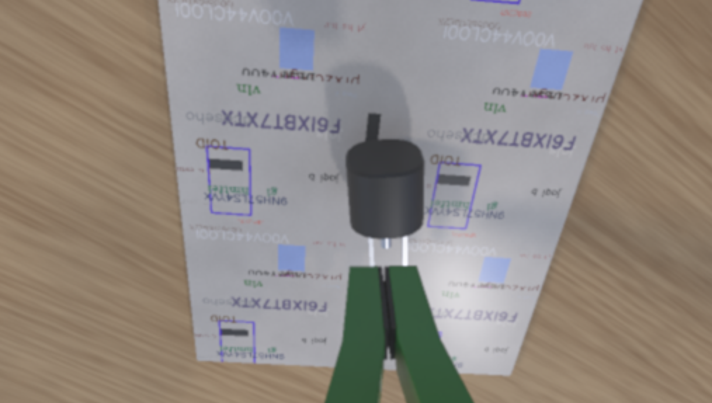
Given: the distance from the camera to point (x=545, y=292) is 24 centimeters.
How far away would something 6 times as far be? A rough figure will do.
144 centimeters
